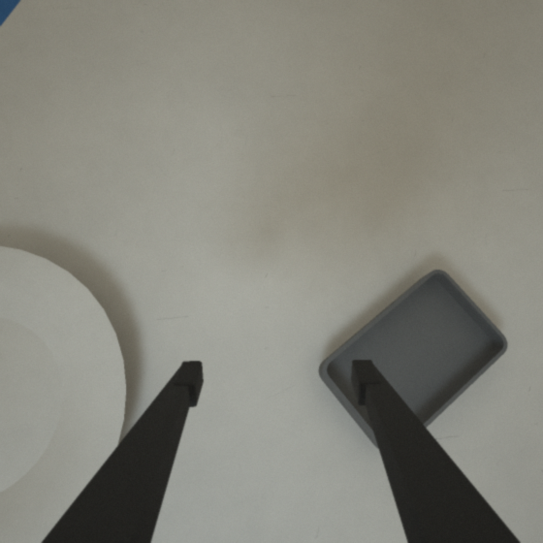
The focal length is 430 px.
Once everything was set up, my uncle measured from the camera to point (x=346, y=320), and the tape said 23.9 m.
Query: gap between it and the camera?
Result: That 23.9 m doesn't fit this picture. I'd estimate 23.9 centimeters.
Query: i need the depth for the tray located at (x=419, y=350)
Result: 23.4 centimeters
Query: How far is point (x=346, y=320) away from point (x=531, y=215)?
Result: 13.6 centimeters
